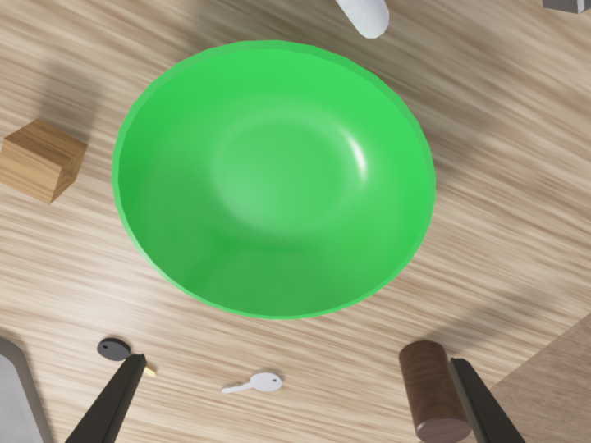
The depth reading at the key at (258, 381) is 308 millimeters.
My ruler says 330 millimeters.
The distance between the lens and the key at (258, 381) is 330 millimeters.
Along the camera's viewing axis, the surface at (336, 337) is 299 millimeters out.
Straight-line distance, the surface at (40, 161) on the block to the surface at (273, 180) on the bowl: 118 millimeters.
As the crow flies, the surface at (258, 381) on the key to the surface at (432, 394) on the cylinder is 147 millimeters.
